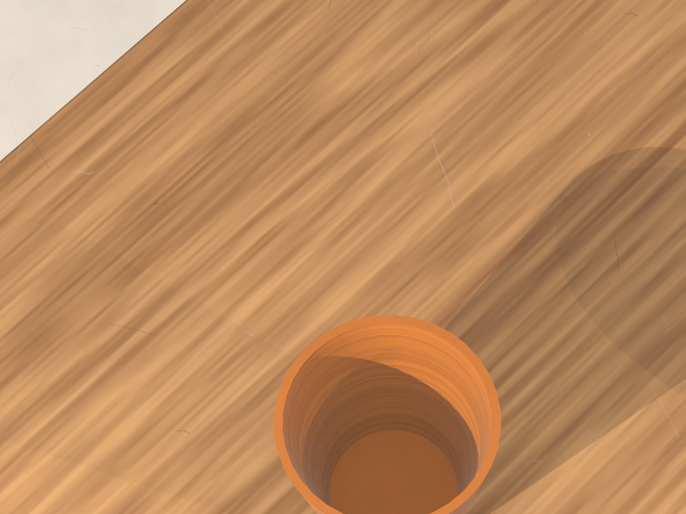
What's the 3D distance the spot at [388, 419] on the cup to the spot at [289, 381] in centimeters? 8 centimetres.
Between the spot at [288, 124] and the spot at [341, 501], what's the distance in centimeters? 16 centimetres.
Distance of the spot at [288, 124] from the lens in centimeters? 86.3 centimetres.
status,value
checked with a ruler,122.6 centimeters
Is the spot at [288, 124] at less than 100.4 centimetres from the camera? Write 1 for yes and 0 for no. 0
